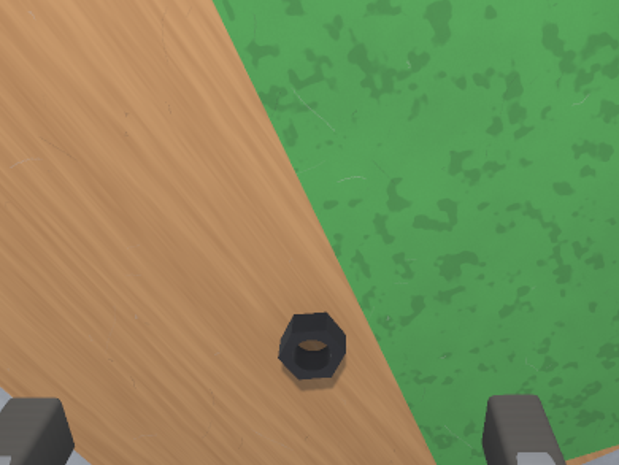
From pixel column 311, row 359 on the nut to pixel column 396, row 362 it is 4 cm.
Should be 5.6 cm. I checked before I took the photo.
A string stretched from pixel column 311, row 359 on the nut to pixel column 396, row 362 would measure 5.6 cm.
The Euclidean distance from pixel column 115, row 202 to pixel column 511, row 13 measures 23.2 cm.
